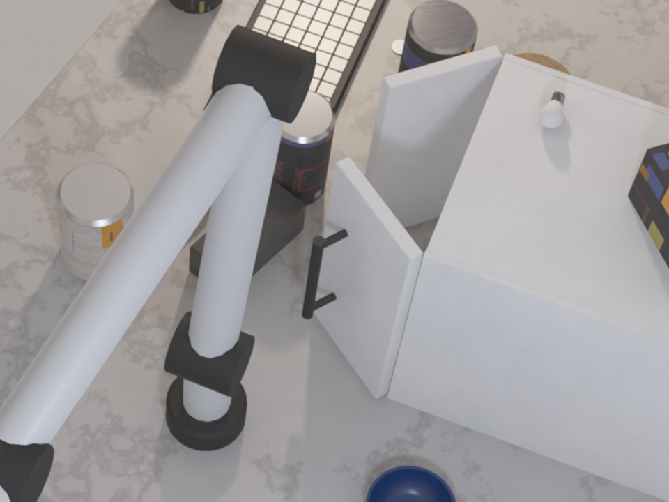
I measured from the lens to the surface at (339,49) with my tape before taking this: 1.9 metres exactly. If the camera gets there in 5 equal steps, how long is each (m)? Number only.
0.38
